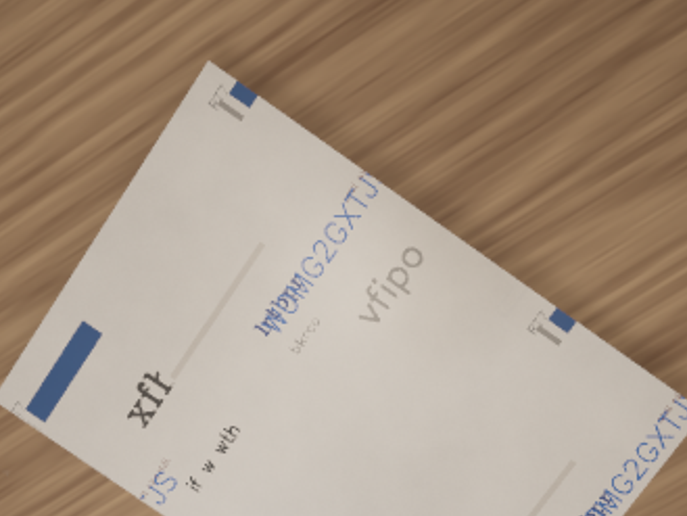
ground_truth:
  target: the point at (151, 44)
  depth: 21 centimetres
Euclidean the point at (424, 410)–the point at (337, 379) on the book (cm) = 3
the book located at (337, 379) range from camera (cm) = 19
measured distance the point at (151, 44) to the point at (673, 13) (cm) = 17
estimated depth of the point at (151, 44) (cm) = 21
